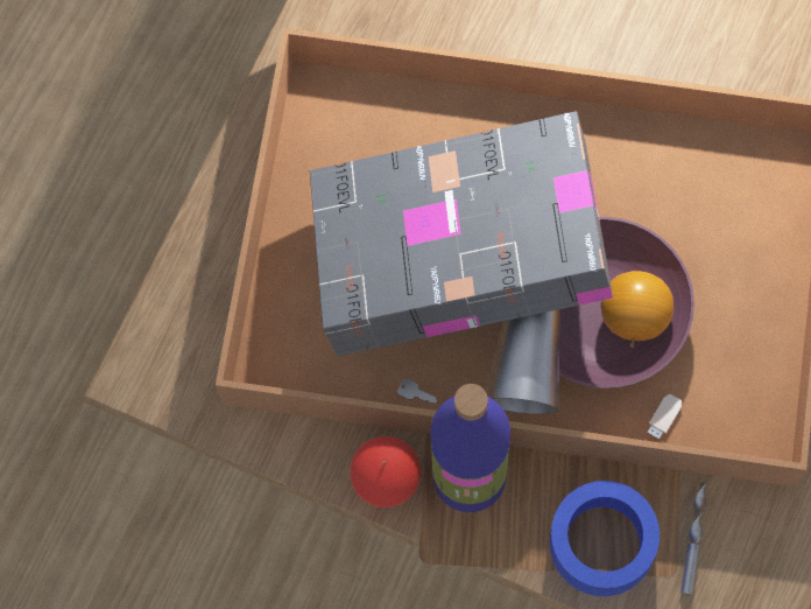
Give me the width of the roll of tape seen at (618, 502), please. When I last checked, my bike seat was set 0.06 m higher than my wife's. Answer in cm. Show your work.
Depth: about 218.8 cm
Endpoints: (550, 538), (658, 538)
Span in the image = 658 - 550 = 108 px
Focal length: about 2190 px
Physical span = depth * span in the image / focal length = 218.8 * 108 / 2190 = 10.8 cm
